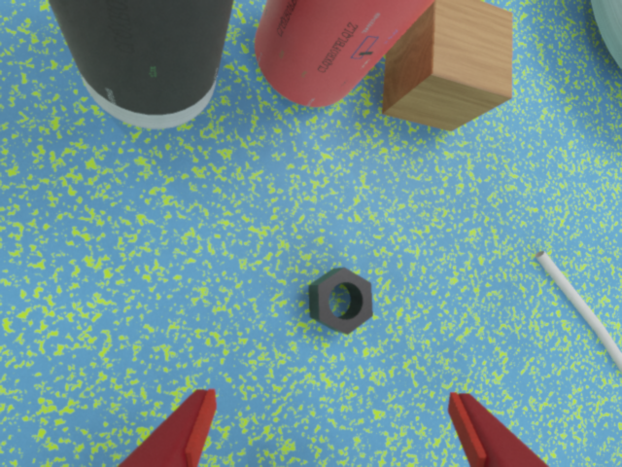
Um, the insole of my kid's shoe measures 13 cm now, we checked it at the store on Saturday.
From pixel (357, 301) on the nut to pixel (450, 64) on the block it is 11 cm.
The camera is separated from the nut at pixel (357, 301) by 19 cm.
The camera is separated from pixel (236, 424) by 17 cm.
